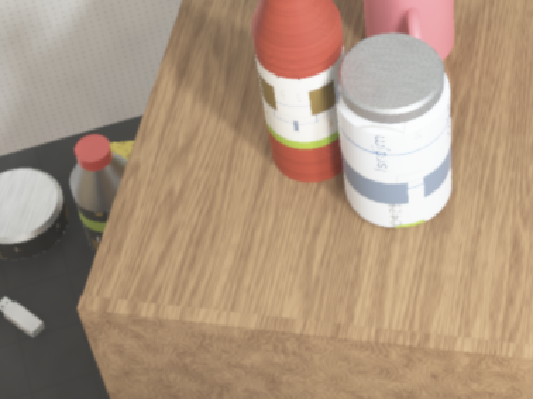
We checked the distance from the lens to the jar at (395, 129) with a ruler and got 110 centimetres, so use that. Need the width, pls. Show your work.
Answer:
Distance from the camera = 110.0 cm (given)
Edge pixels: (339, 132), (448, 128)
Apparent span = sqrt((448 - 339)**2 + (132 - 128)**2) = 109 px
Focal length ~ 1550 px
Real span = distance from the camera * apparent span / focal length = 110.0 * 109 / 1550 = 7.7 cm
